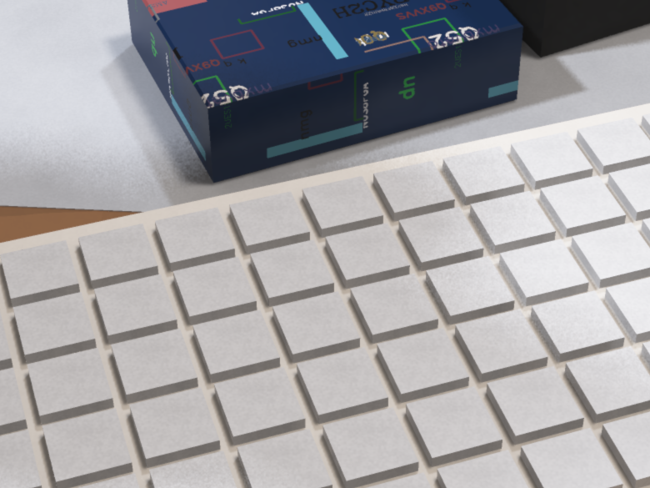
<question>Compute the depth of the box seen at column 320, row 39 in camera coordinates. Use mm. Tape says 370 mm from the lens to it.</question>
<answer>370</answer>
